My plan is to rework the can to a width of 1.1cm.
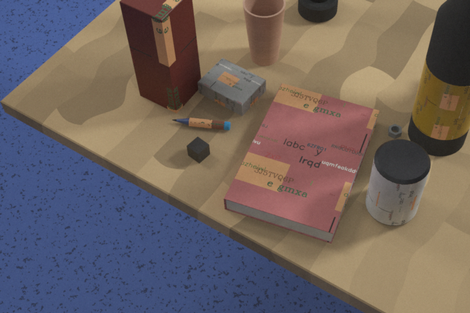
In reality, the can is 7.1cm wide.
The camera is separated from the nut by 108.8cm.
